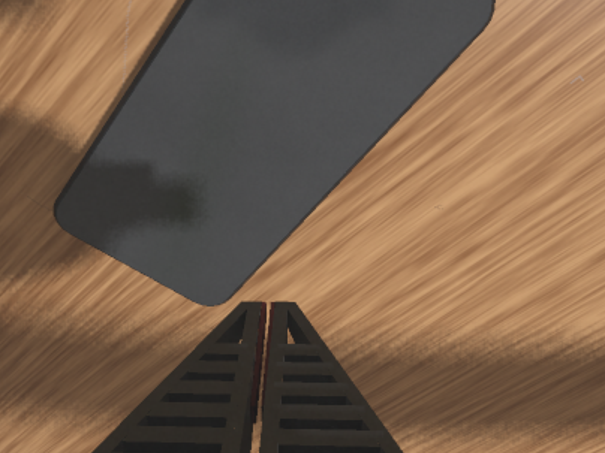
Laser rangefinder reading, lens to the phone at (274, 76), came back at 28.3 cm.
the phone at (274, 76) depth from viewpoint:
28.3 cm
